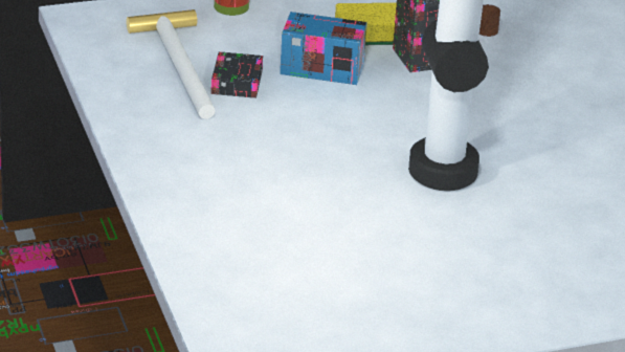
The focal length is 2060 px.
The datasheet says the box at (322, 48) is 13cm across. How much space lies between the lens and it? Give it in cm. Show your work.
Actual span = 13.0 cm, as given
Endpoints: (281, 42), (363, 53)
Span in pixels = √((363 - 281)² + (53 - 42)²) = 83 px
Depth = focal length × actual span / span in pixels = 2060 × 13.0 / 83 = 322.7 cm
